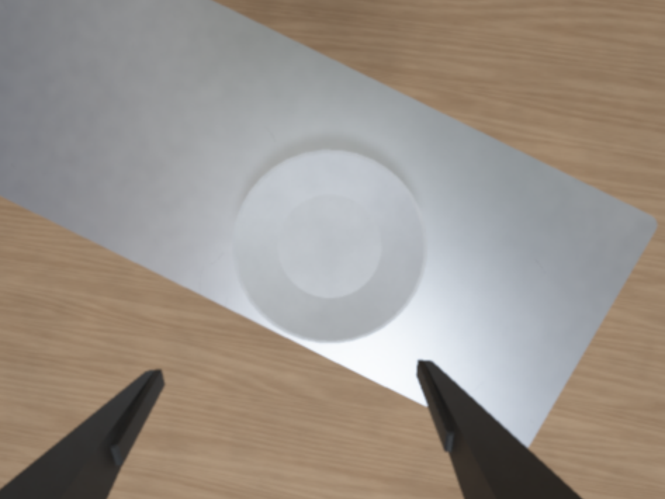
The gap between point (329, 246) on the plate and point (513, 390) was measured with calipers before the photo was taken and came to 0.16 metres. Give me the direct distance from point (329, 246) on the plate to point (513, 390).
0.16 metres
